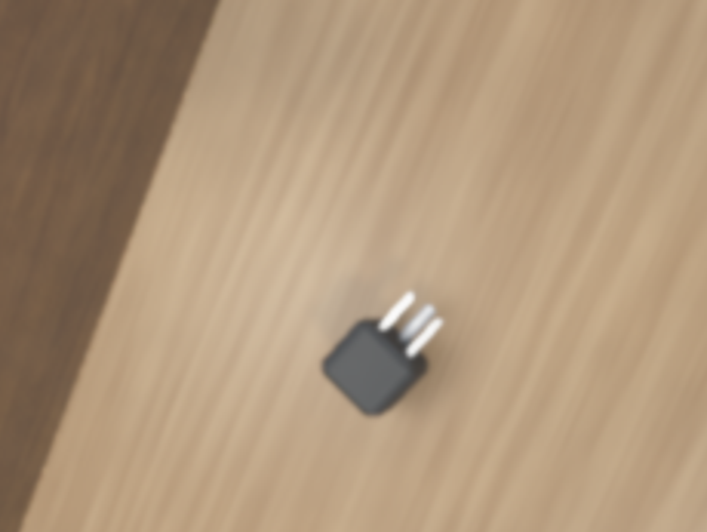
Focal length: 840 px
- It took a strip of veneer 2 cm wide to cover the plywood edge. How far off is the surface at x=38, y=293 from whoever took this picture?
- 136 cm.
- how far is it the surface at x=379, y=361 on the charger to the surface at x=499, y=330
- 5 cm.
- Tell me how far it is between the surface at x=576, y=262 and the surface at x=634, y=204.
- 3 cm.
